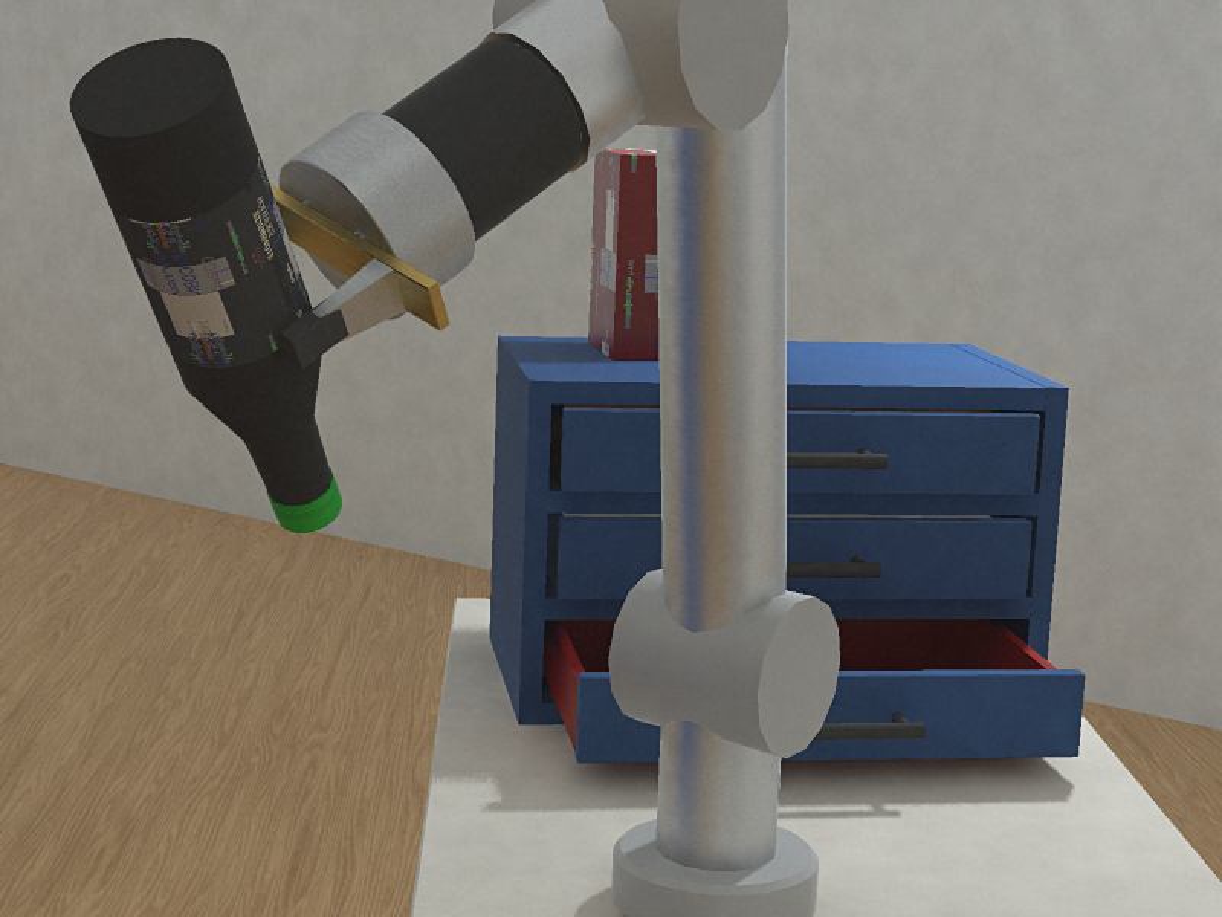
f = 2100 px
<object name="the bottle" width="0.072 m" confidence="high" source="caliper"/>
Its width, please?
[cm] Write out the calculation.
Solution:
Real size = 7.2 cm (from the question)
Answer: 7.2 cm
